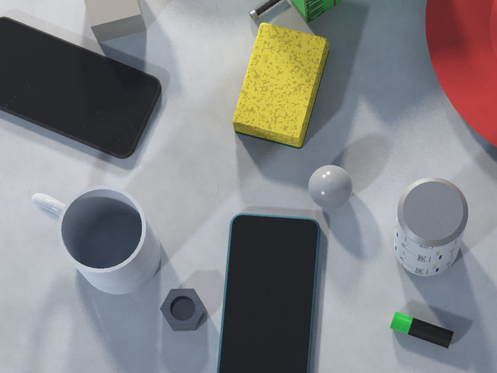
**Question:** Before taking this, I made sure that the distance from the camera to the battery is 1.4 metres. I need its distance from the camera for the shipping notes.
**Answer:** 1.4 metres

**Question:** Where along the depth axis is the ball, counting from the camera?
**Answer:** 1.4 metres

